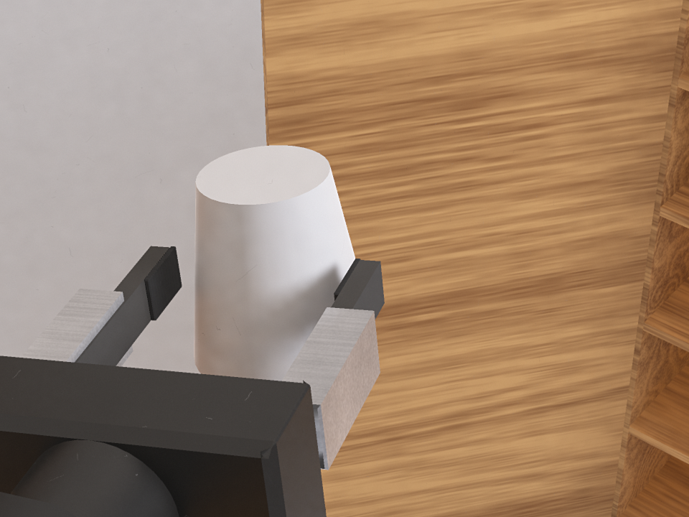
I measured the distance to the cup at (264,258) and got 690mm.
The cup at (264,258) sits 690mm from the camera.
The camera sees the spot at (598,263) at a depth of 1694mm.
